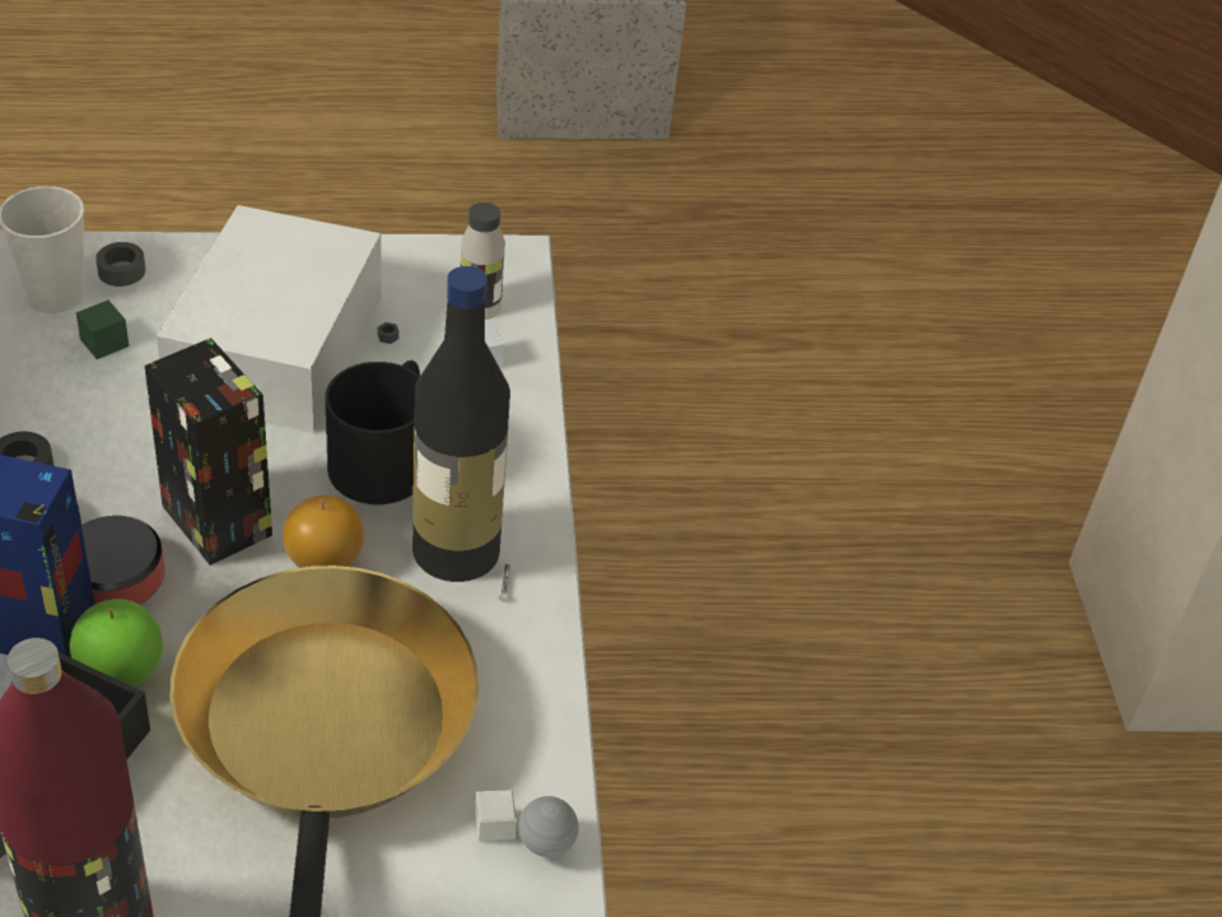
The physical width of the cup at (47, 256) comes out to 7cm.
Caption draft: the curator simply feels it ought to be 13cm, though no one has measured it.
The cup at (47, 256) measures 7cm across.
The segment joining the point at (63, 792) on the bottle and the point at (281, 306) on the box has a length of 67cm.
